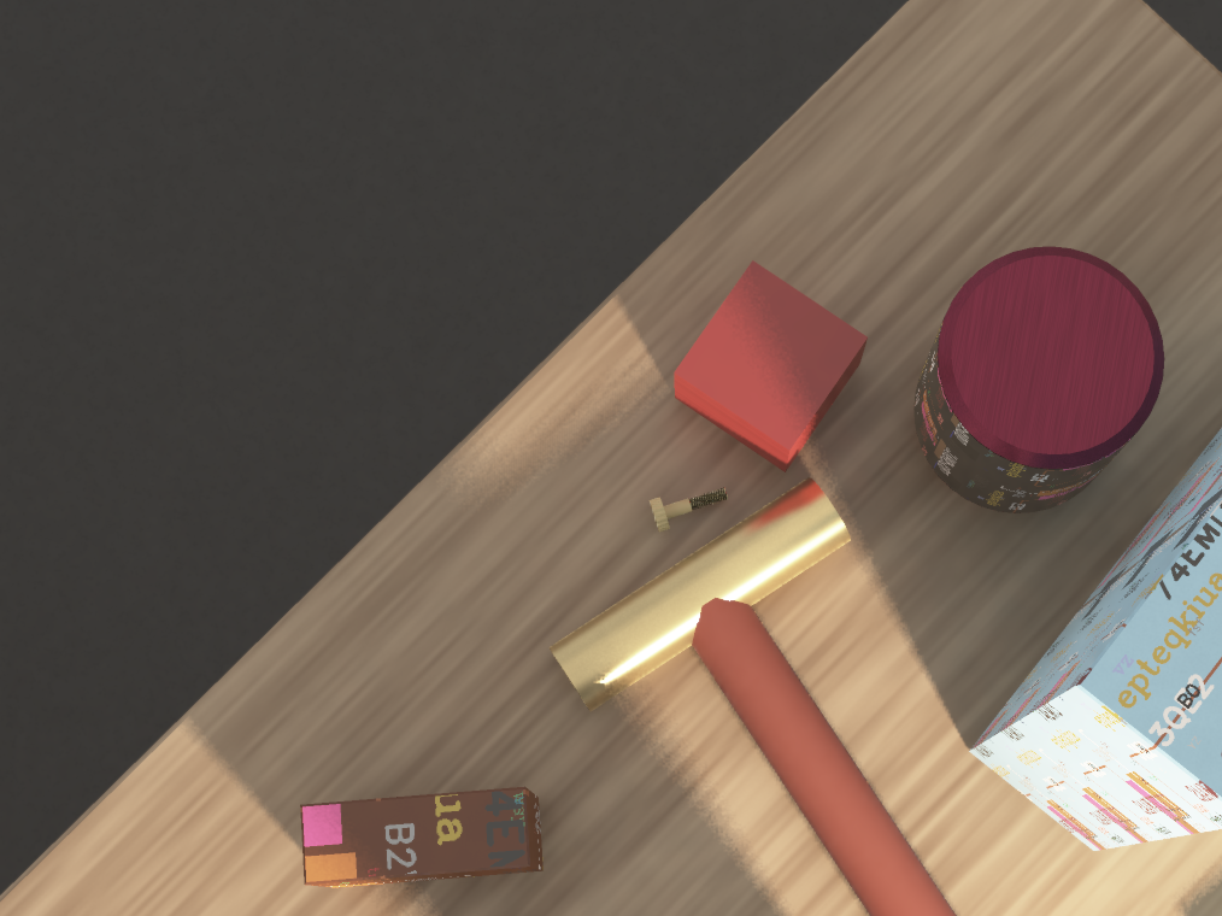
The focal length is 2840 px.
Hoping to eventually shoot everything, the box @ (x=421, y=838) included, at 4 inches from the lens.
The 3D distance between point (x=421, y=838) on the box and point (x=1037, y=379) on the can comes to 10 inches.
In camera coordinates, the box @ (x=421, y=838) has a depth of 36 inches.
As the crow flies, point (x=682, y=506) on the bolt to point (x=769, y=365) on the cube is 3 inches.
